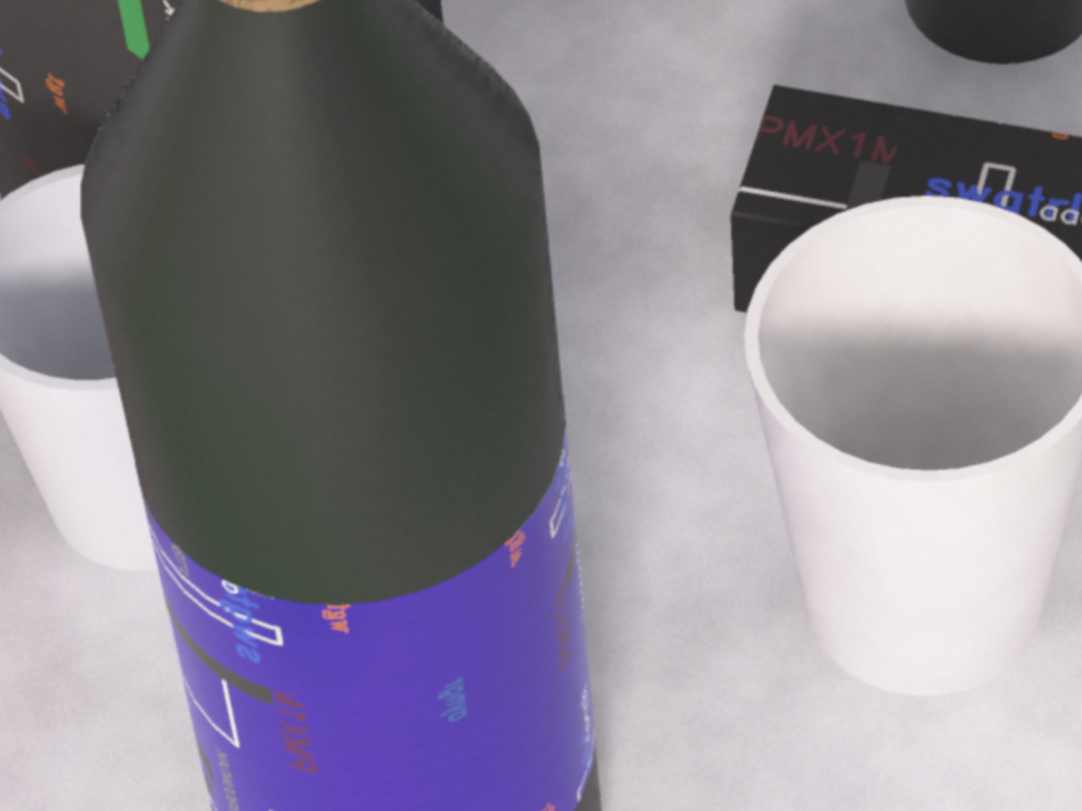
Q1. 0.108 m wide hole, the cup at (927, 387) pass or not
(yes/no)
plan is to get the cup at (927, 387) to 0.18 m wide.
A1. Yes.

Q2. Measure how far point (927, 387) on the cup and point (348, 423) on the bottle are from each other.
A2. 0.248 m

